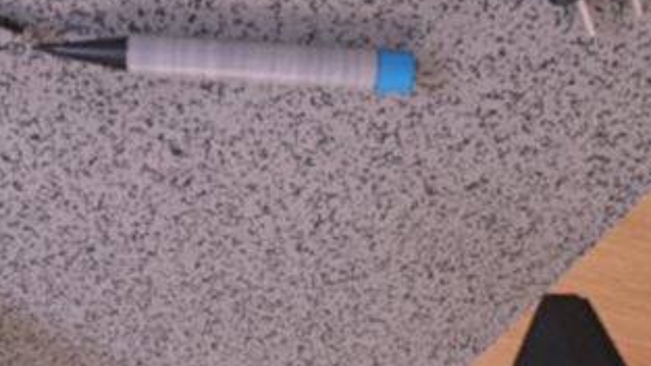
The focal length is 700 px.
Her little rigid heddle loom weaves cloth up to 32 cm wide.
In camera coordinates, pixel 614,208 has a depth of 27 cm.
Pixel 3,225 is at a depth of 25 cm.
